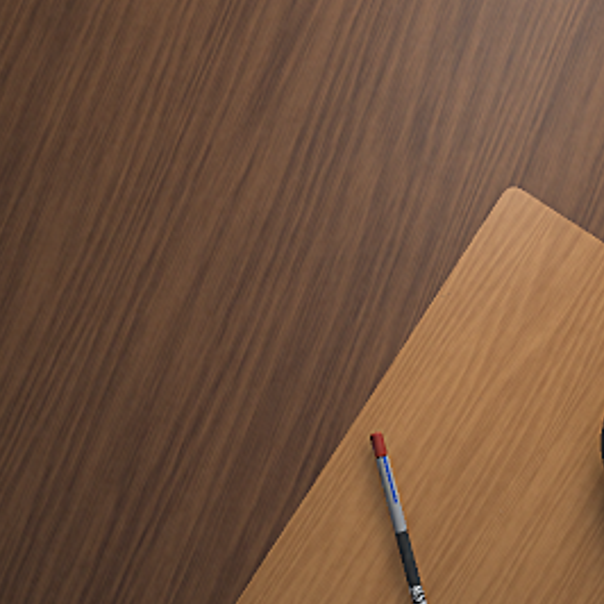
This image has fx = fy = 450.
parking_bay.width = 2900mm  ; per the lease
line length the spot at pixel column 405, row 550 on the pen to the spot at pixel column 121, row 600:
164mm
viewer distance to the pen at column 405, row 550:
220mm
